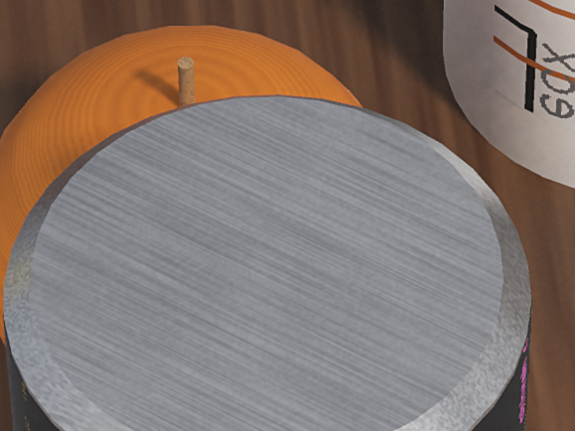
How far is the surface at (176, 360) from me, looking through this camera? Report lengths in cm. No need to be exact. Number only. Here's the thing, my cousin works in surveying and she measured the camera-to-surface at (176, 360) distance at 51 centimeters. 51
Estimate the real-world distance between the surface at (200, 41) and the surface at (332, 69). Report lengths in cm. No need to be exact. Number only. 7
